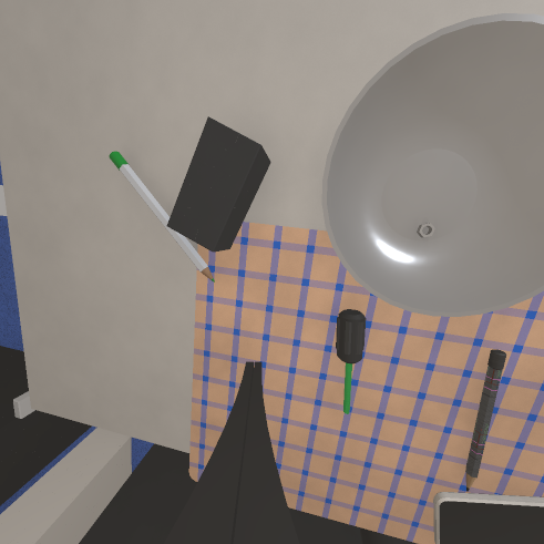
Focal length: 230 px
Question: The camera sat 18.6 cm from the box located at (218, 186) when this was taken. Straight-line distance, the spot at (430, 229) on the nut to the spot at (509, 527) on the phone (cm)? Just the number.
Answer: 31.7

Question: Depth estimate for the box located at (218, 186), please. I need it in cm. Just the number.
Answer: 18.6

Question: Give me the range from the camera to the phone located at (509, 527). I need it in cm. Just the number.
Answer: 22.3

